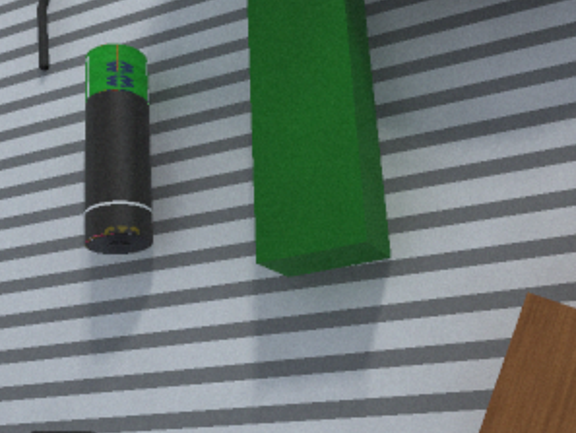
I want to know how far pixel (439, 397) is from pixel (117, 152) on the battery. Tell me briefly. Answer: Around 5 inches.
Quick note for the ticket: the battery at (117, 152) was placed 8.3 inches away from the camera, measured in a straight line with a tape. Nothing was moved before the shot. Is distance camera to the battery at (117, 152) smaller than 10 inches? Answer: Yes
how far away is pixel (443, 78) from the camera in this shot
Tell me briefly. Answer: It's 7.4 inches away.
